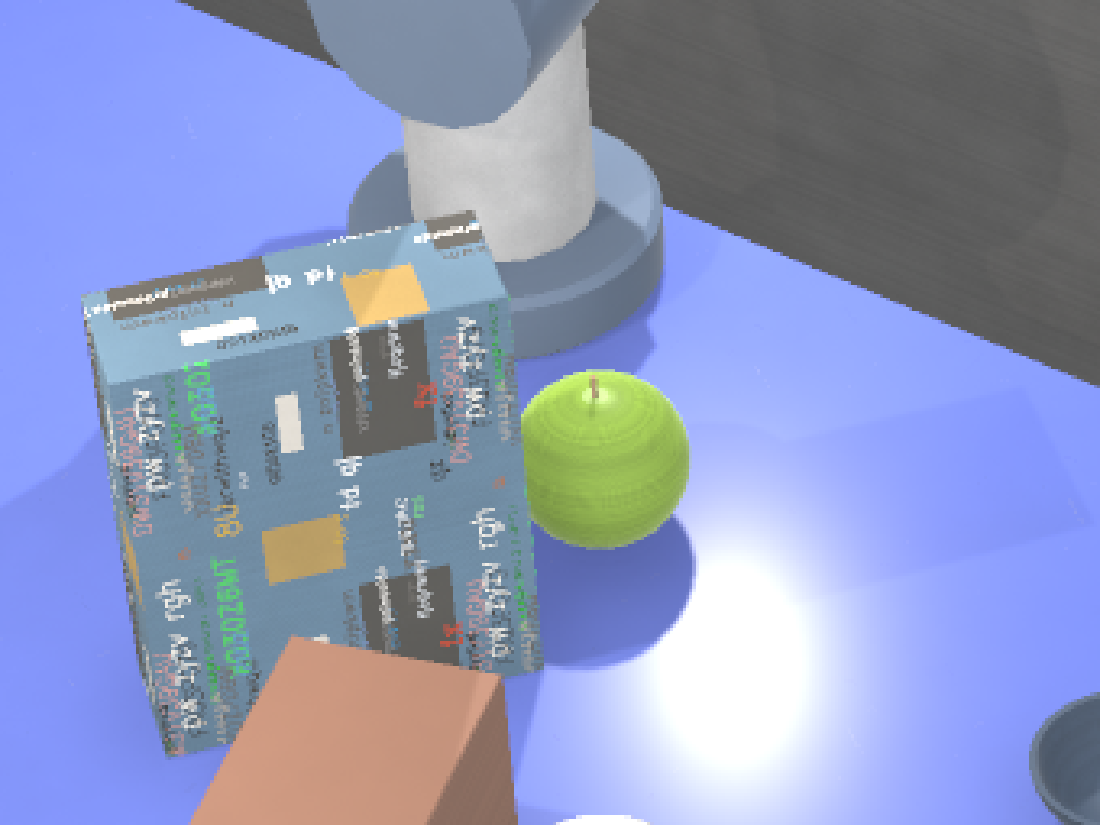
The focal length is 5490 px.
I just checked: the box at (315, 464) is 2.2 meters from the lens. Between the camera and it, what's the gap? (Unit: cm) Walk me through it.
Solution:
Depth = 220.0 cm (given)
There's nothing to calculate: the depth is 220.0 cm.
